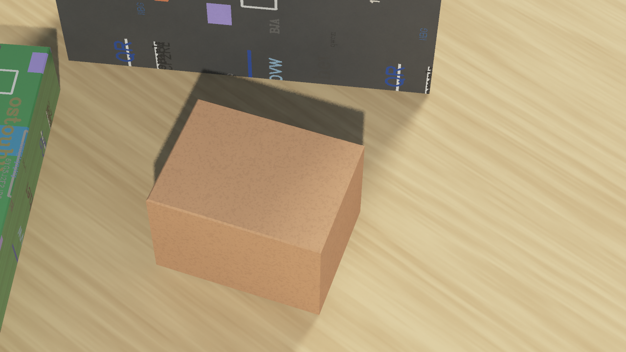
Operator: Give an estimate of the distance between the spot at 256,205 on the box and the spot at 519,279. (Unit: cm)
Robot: 14.3 cm
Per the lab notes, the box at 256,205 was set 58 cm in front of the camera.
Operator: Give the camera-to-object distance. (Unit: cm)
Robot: 58 cm
